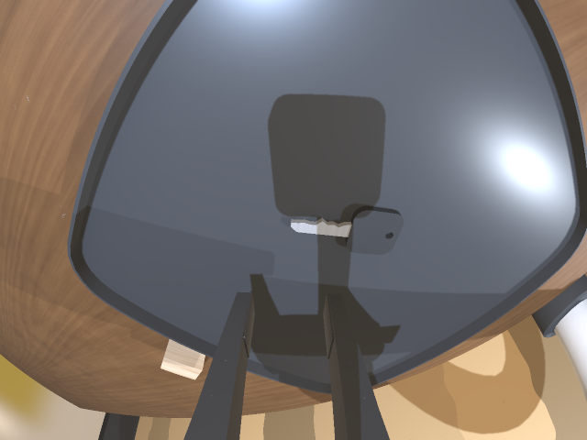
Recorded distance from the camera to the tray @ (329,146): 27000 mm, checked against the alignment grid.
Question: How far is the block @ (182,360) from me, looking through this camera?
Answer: 171 mm

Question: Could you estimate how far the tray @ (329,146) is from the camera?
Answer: It looks closer to 101 mm, so I'd double-check that 27000 mm.

